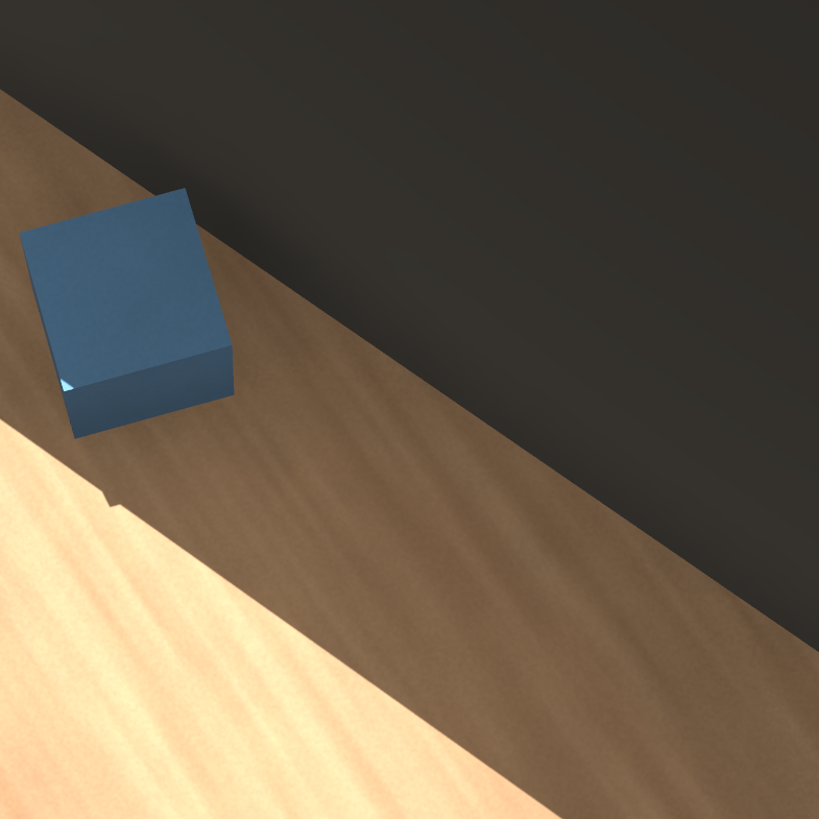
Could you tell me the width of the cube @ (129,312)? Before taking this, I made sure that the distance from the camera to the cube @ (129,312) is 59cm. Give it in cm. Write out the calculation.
Depth ~ 59.0 cm (from the question)
Edge pixels: (46, 336), (215, 289)
Size in pixels = sqrt((215 - 46)**2 + (336 - 289)**2) = 175 px
Focal length ~ 3040 px
True size = depth * size in pixels / focal length = 59.0 * 175 / 3040 = 3.4 cm
